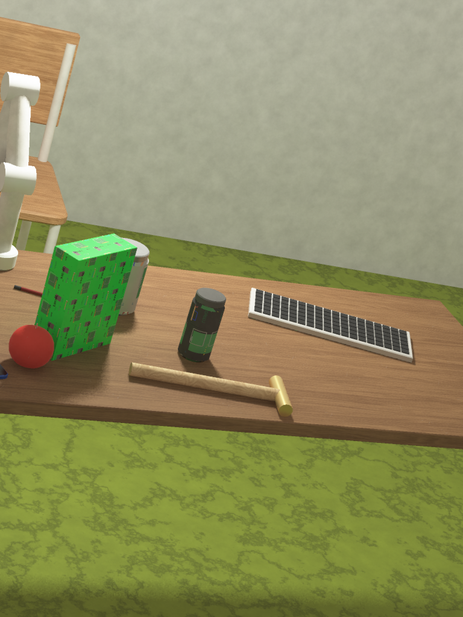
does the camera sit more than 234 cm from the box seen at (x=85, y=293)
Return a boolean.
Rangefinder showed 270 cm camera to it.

True

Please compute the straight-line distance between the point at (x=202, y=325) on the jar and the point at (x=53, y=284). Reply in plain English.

The distance from the point at (x=202, y=325) on the jar to the point at (x=53, y=284) is 30 cm.

